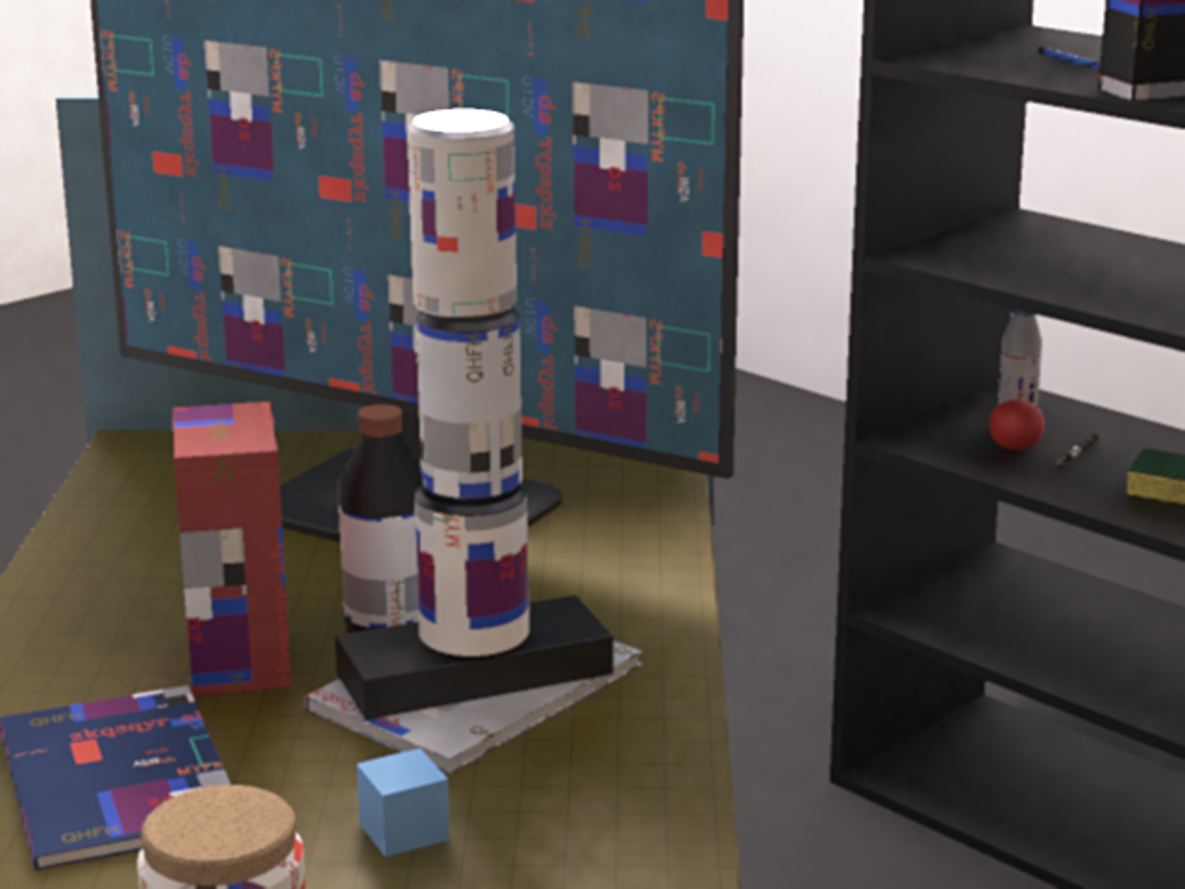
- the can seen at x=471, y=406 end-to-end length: 0.12 m
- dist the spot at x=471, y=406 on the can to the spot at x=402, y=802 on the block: 0.26 m
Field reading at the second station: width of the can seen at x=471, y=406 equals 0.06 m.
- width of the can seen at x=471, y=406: 0.06 m
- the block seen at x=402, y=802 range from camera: 1.18 m
